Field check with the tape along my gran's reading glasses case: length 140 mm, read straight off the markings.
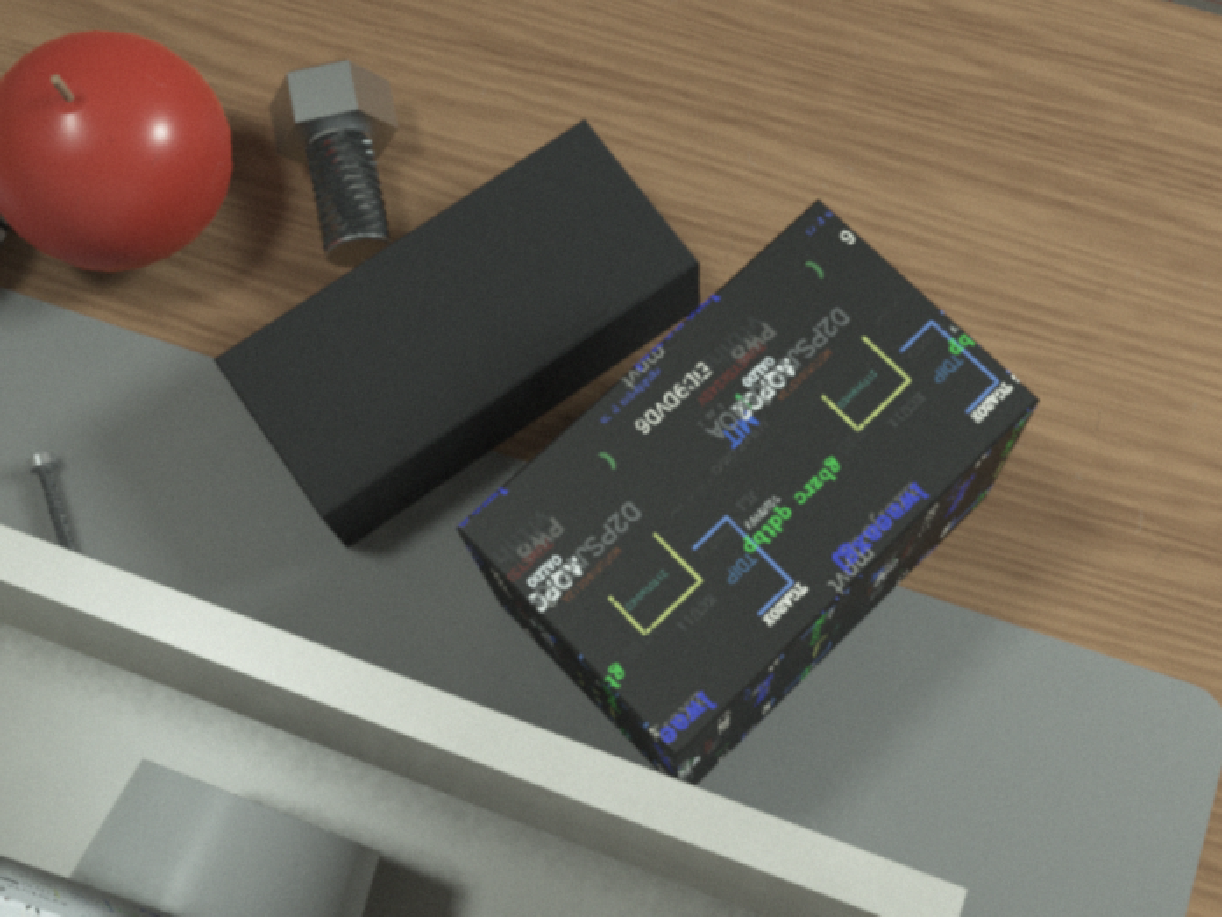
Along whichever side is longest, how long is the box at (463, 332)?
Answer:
121 mm
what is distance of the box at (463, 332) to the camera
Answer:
460 mm
